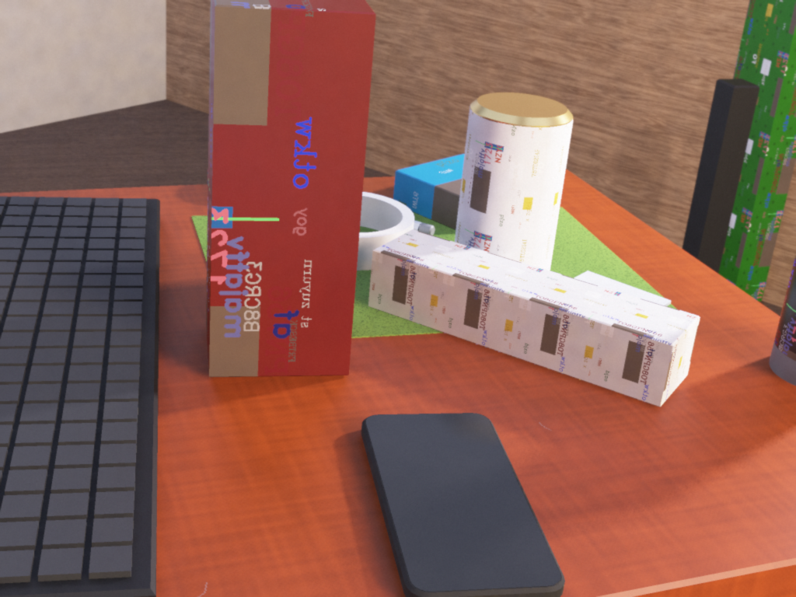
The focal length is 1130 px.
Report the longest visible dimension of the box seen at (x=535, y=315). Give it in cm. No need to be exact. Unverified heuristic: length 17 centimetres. 20
